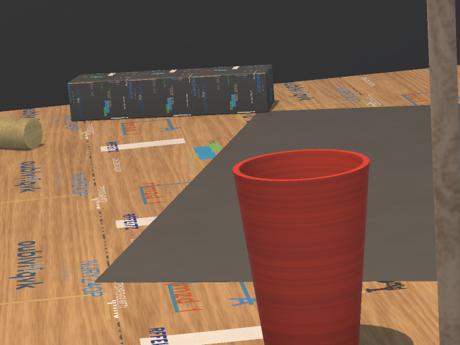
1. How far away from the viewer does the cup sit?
About 76.3 centimeters.
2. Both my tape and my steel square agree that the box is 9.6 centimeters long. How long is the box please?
9.6 centimeters.
